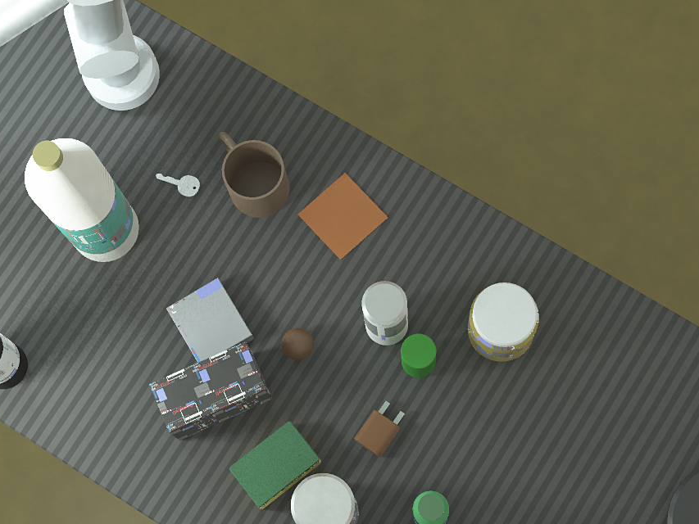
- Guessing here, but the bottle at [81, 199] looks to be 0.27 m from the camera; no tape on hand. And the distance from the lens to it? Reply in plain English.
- Depth: 1.68 m.
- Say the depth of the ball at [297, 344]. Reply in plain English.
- It's roughly 1.83 m from the lens.
